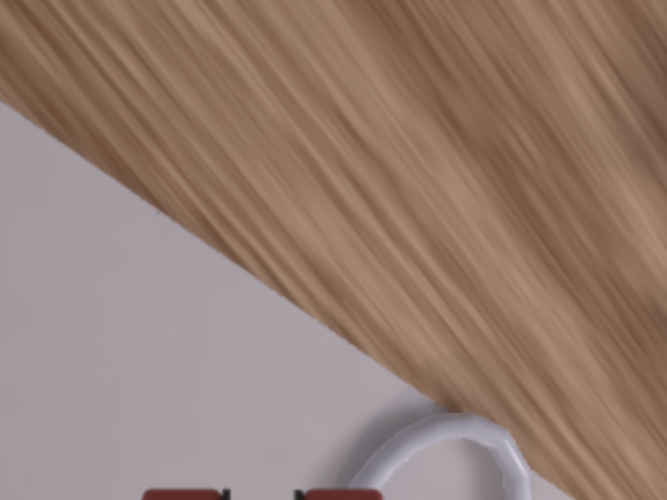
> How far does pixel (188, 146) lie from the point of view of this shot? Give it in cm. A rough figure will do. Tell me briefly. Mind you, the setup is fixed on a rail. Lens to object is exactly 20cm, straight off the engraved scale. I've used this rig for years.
It's 20cm, as stated.
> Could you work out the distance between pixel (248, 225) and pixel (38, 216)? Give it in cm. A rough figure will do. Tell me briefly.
5cm
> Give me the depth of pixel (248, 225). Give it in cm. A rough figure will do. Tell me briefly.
21cm.
